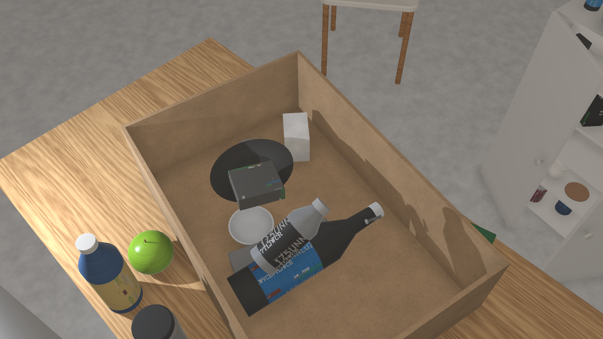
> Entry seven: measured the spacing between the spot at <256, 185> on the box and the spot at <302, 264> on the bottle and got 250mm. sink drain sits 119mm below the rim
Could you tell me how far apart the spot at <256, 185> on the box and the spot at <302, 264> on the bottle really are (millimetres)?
250mm
